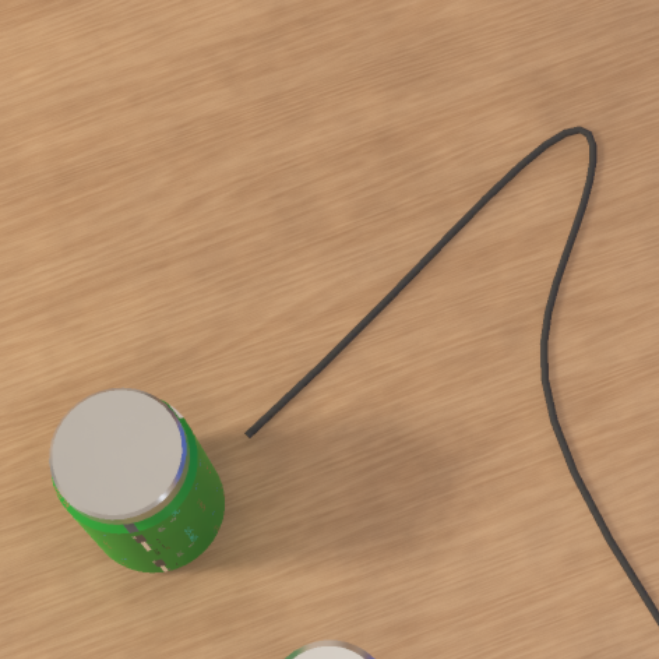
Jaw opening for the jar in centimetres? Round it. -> about 8 cm
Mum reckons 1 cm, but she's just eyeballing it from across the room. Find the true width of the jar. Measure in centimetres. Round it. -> about 8 cm
